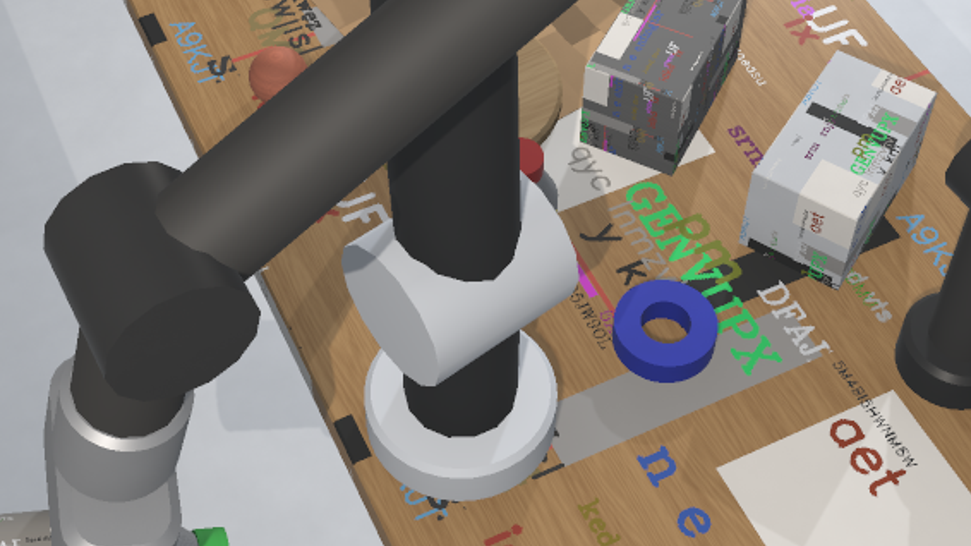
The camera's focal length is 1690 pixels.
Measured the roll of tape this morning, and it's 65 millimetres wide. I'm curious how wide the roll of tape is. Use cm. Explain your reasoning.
Real size = 6.5 cm, as given
So the width is 6.5 cm.
